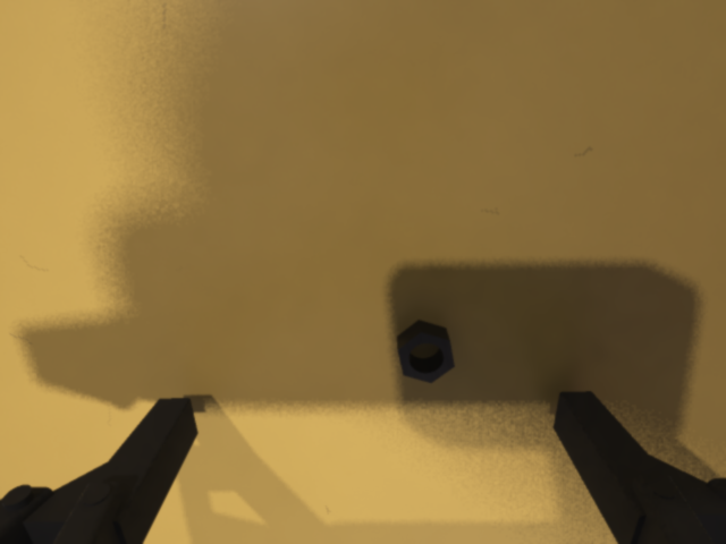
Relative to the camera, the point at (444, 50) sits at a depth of 0.085m.
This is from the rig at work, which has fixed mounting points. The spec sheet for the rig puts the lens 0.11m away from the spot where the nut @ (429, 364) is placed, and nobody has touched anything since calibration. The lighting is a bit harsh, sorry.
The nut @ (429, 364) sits 0.11m from the camera.
